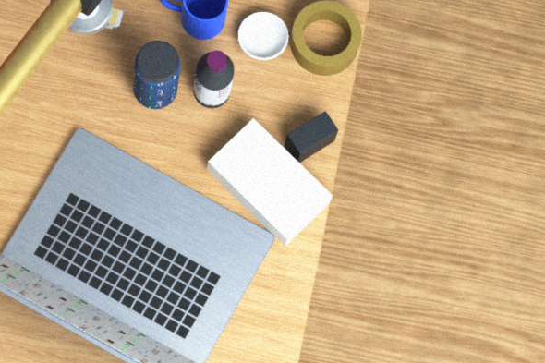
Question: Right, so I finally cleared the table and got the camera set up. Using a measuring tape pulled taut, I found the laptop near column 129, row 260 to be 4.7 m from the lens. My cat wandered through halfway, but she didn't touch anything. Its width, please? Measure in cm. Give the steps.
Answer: Depth: about 470.0 cm (your figure)
Endpoints: (31, 203), (231, 315)
Apparent size = sqrt((231 - 31)^2 + (315 - 203)^2) = 229 px
Focal length: about 2560 px
Actual size = depth * apparent size / focal length = 470.0 * 229 / 2560 = 42.0 cm
